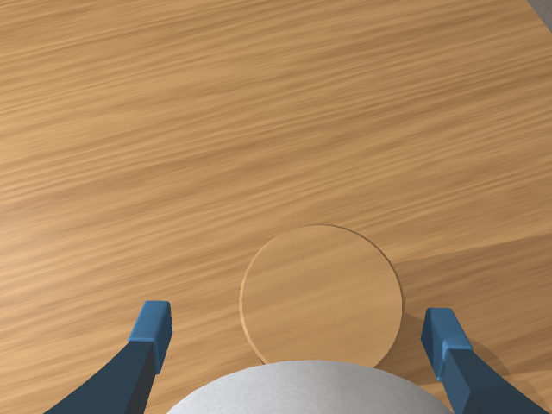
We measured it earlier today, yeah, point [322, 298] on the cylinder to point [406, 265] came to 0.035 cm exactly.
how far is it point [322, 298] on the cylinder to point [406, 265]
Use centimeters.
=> It looks closer to 9.6 cm, so I'd double-check that 0.035 cm.
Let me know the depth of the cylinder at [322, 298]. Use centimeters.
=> 15 cm
